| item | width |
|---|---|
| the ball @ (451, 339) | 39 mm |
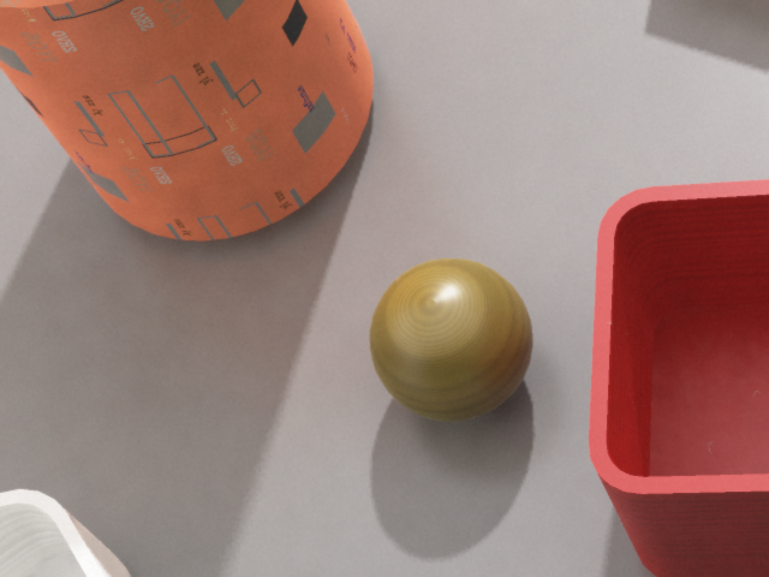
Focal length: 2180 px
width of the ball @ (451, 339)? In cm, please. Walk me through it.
Actual size = 3.9 cm (from the question)
So the width is 3.9 cm.
